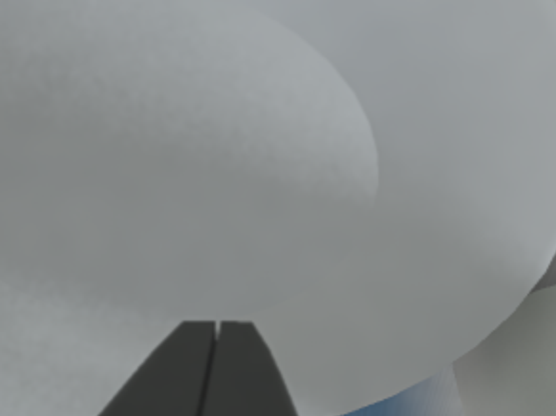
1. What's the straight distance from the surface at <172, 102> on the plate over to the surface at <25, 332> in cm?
The distance is about 8.7 centimetres.
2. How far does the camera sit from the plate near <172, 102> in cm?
I'd estimate 13.1 centimetres.
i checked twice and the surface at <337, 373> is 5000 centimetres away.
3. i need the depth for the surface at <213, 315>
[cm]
That's 18.2 centimetres.
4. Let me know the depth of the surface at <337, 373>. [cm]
I think there's been a mix-up: it looks like 18.6 centimetres, not 5000 centimetres.
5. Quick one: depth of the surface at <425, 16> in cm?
Depth: 10.8 centimetres.
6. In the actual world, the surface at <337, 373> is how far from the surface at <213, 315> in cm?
About 3.9 centimetres apart.
